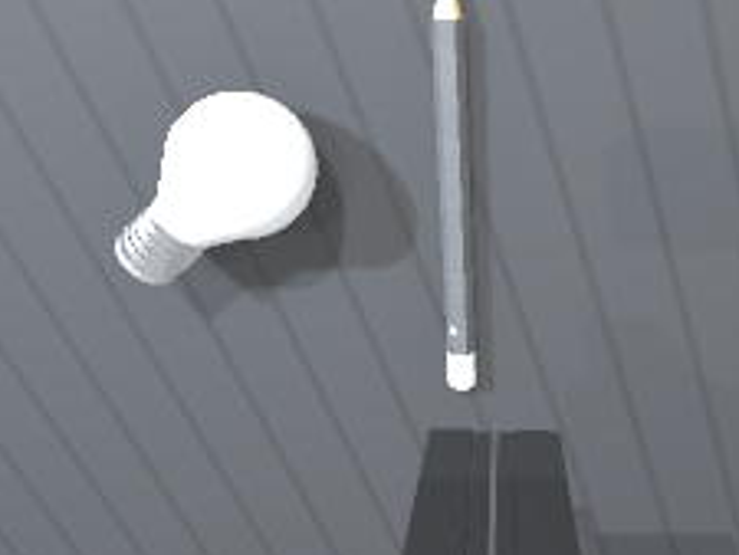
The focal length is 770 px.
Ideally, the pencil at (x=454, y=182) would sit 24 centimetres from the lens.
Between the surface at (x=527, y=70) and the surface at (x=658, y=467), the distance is 13 centimetres.
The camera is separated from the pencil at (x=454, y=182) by 19 centimetres.
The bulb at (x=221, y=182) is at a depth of 17 centimetres.
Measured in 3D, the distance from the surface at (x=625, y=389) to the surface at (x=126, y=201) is 15 centimetres.
